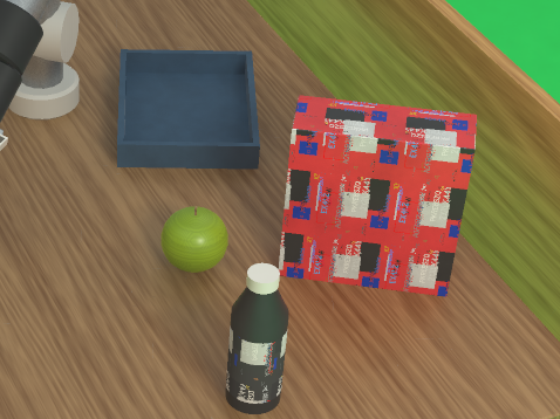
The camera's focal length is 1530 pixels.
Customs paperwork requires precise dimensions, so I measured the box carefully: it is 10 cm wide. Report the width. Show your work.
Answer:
Real span: about 10.0 cm (from the question)
So the width is 10.0 cm.
